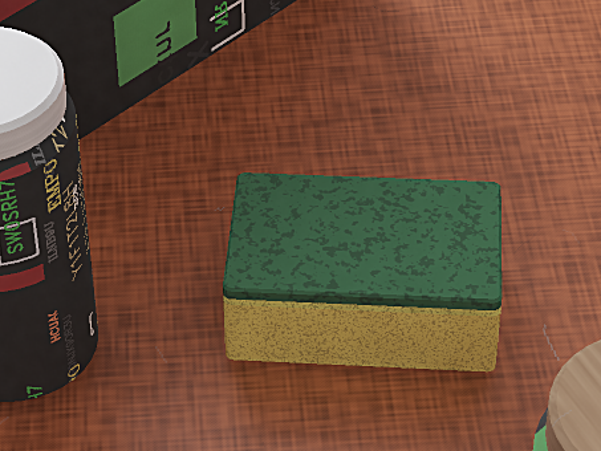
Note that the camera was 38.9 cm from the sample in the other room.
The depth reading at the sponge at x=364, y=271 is 75 cm.
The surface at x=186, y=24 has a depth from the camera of 88.3 cm.
